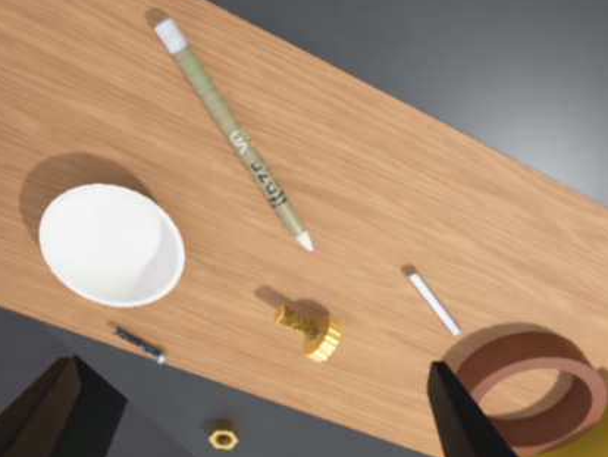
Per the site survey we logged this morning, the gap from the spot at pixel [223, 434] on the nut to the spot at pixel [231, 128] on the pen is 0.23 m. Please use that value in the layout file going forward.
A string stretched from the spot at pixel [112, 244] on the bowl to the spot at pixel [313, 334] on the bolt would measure 0.131 m.
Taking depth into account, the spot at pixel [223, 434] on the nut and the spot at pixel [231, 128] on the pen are 0.23 m apart.
